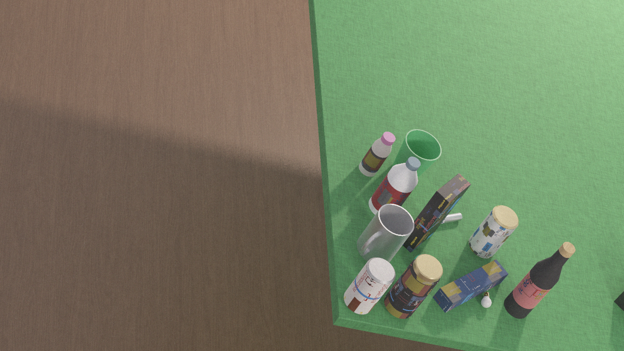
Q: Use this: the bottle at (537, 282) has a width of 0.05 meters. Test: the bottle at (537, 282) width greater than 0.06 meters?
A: nope
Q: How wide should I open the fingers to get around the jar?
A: 0.06 meters
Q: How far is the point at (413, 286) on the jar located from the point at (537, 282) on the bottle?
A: 0.26 meters
